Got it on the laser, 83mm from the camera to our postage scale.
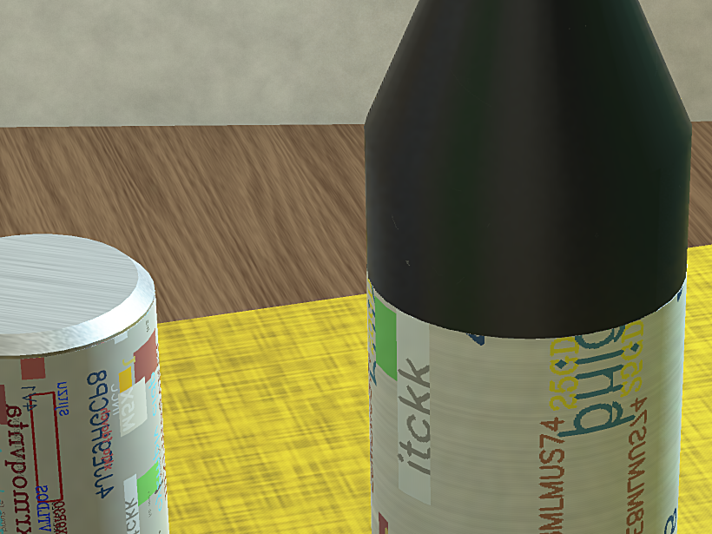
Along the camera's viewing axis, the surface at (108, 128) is 3103mm out.
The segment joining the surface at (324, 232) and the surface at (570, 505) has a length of 2212mm.
